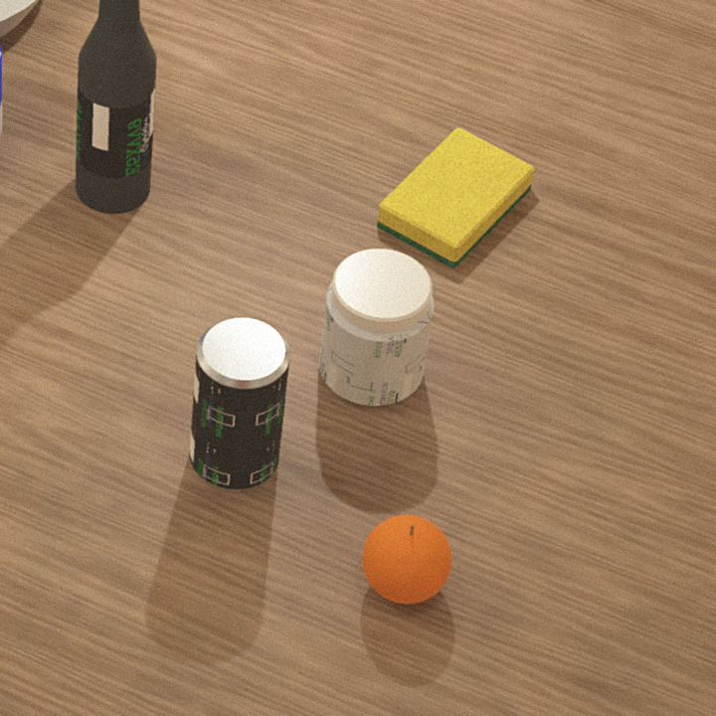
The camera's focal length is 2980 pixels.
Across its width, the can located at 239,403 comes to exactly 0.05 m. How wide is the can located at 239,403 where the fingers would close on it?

0.05 m

